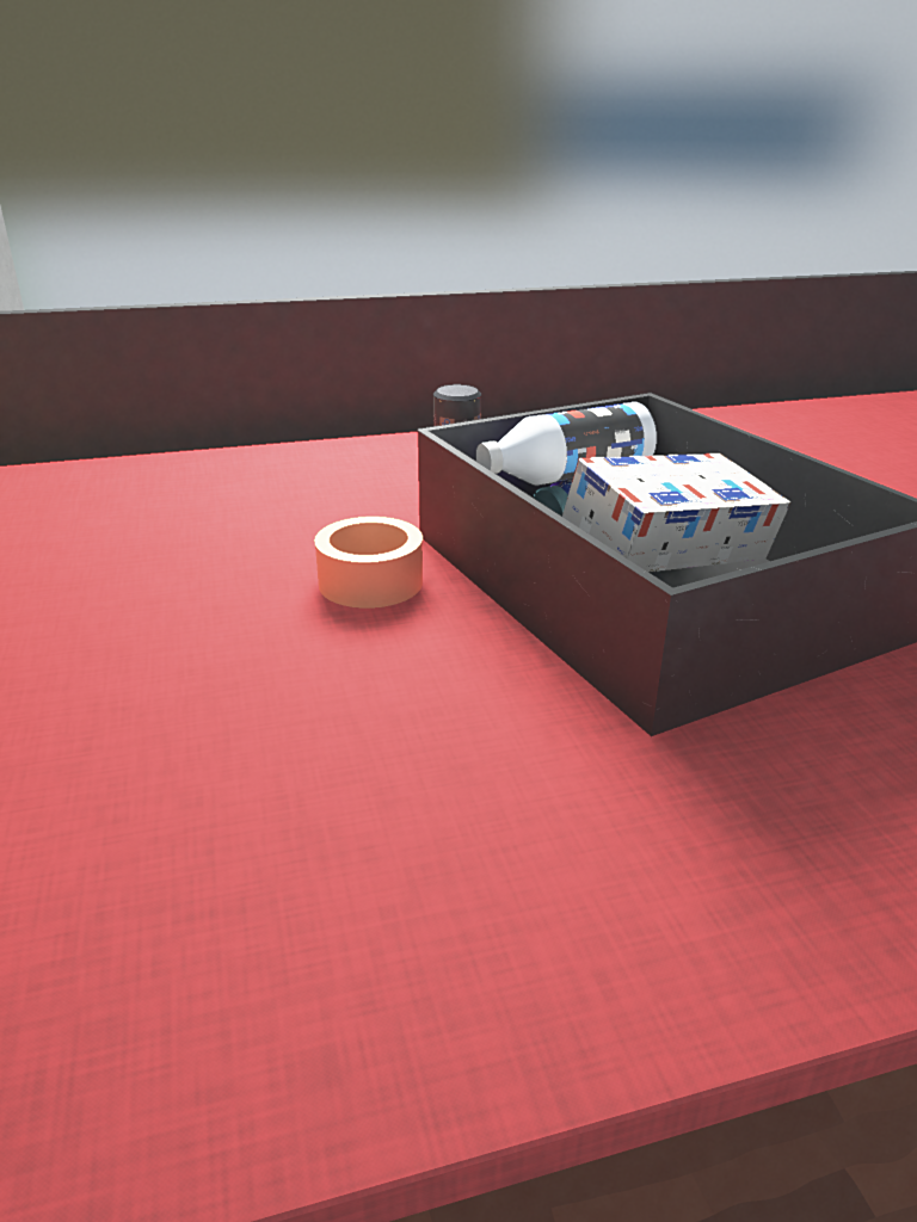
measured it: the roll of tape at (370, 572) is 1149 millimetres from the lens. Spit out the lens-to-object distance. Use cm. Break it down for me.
Depth = 114.9 cm (as stated)
Answer: 114.9 cm
